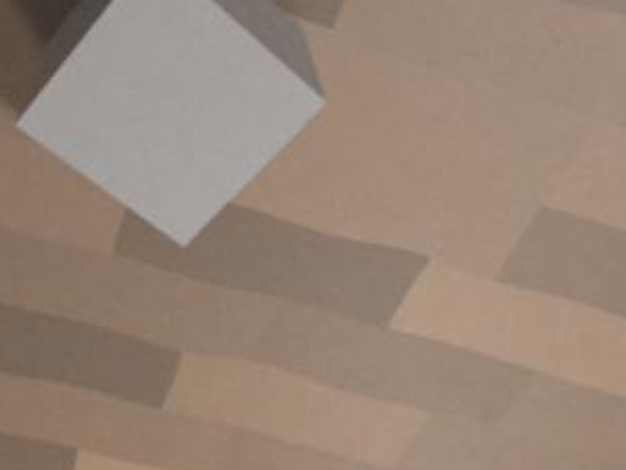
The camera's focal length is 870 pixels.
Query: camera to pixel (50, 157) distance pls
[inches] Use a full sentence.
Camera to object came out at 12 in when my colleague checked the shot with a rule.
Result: The depth at pixel (50, 157) is 12 in.
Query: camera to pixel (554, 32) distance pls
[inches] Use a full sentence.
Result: Relative to the camera, pixel (554, 32) sits at a depth of 12.1 in.
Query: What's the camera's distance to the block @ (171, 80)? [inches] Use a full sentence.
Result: Relative to the camera, the block @ (171, 80) sits at a depth of 9.2 in.
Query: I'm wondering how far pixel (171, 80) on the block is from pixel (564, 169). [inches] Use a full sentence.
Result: Going straight from pixel (171, 80) on the block to pixel (564, 169) covers 6.4 in.
